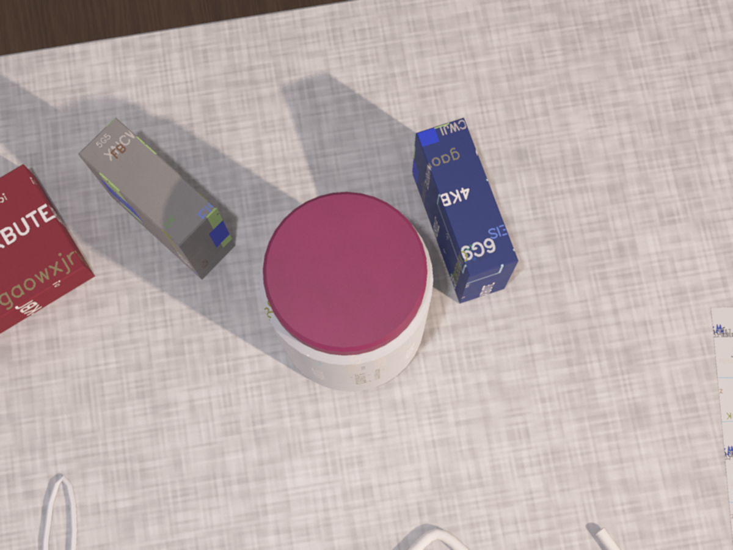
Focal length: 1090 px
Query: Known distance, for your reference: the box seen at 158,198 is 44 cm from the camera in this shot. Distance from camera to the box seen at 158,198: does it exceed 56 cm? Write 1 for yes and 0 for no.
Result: 0
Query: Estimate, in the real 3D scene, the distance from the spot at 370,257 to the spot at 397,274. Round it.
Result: roughly 1 cm
